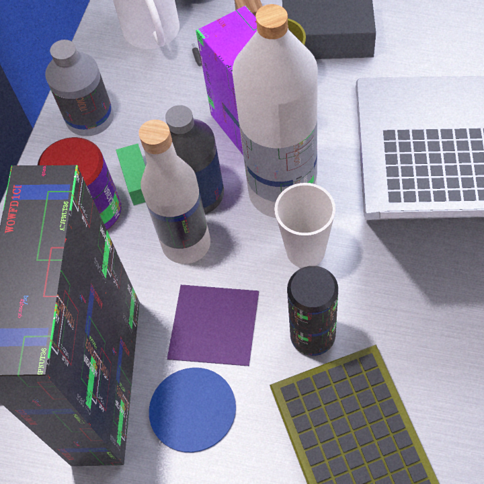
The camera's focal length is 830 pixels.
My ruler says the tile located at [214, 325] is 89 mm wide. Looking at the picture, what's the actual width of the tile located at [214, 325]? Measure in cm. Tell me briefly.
No need to estimate: it's 8.9 cm.
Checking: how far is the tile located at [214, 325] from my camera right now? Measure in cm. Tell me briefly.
91.3 cm.
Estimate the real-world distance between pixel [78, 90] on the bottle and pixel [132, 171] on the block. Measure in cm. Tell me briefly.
I get 10.9 cm.
